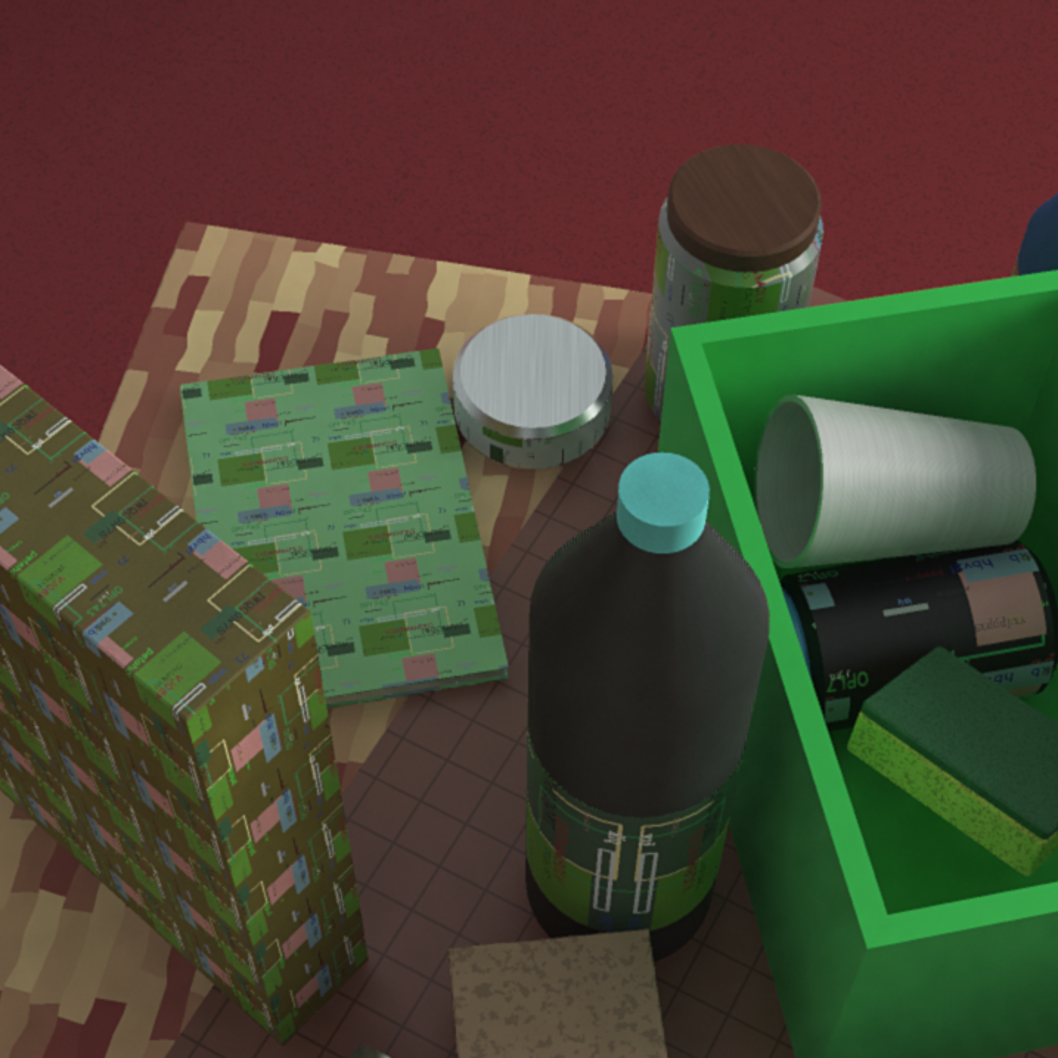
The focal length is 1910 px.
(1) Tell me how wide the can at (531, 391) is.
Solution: Approx. 83 millimeters.
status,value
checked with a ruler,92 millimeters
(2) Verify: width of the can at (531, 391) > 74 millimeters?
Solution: Yes.
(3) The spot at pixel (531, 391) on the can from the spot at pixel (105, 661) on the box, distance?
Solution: Approx. 477 millimeters.
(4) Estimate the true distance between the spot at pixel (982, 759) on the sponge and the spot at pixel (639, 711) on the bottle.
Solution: Approx. 236 millimeters.
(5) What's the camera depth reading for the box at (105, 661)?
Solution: Approx. 682 millimeters.
